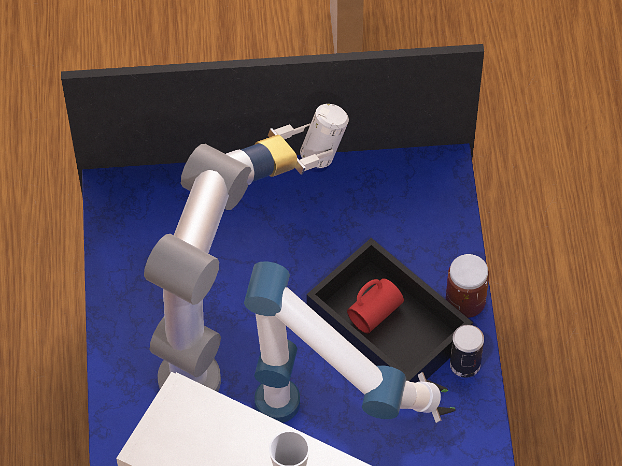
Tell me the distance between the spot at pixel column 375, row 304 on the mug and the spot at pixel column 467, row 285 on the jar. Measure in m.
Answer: Approx. 0.21 m
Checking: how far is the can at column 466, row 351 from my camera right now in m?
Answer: Approx. 4.42 m
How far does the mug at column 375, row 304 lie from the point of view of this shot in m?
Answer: Approx. 4.53 m
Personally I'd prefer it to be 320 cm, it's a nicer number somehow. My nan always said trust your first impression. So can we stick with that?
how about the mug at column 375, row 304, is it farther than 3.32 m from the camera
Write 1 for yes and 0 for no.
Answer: 1
